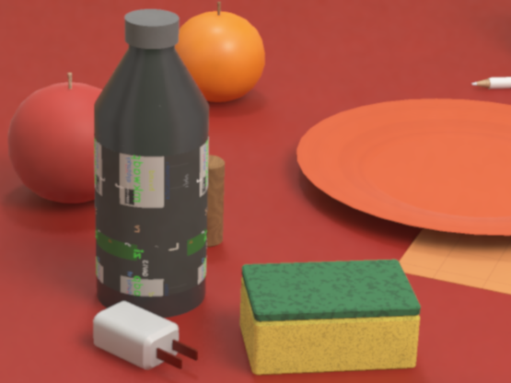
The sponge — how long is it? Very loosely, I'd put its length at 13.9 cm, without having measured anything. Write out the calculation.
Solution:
Distance from the camera ≈ 89.5 cm
Edge pixels: (240, 320), (418, 314)
Size in the image = sqrt((418 - 240)^2 + (320 - 314)^2) = 178 px
Focal length ≈ 1610 px
True size = distance from the camera * size in the image / focal length = 89.5 * 178 / 1610 = 9.9 cm
